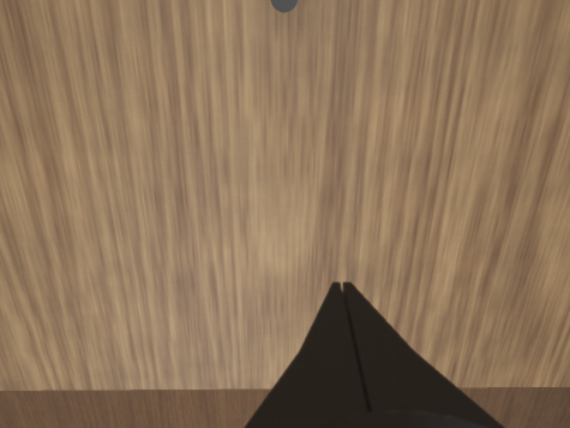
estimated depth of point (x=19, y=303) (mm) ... 454
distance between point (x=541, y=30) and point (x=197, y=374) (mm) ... 428
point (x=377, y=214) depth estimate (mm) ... 419
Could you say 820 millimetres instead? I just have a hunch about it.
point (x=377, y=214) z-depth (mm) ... 419
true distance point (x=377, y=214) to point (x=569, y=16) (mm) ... 197
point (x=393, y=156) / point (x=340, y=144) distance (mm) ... 44
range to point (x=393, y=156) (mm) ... 393
